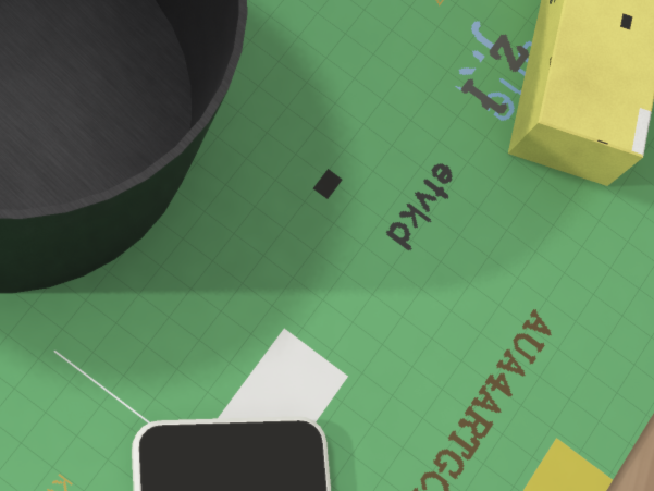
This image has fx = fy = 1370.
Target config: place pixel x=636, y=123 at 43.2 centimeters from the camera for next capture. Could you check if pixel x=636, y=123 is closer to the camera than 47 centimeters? no
